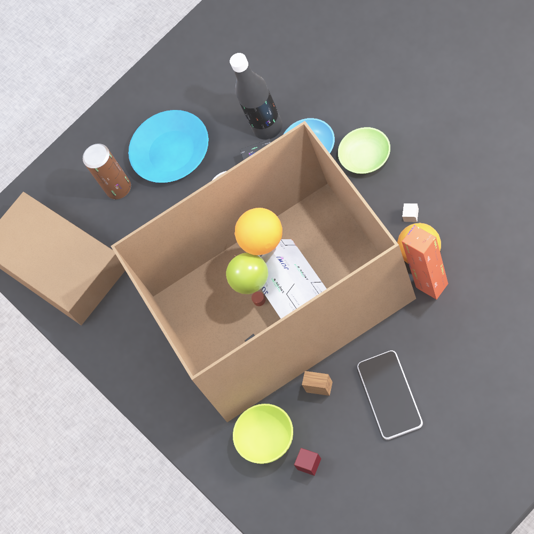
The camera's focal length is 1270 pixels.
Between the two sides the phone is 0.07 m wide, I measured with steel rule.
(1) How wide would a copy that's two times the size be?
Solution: 0.14 m
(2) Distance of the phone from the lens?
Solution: ~2.13 m
